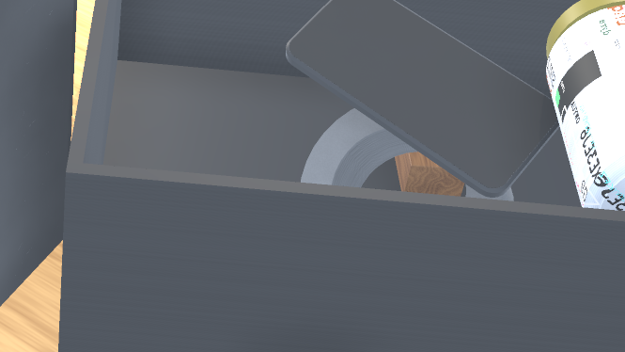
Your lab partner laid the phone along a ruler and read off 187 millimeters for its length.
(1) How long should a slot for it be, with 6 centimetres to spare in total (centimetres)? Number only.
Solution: 24.7
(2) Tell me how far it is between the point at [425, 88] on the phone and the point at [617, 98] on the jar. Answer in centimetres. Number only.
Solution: 15.4
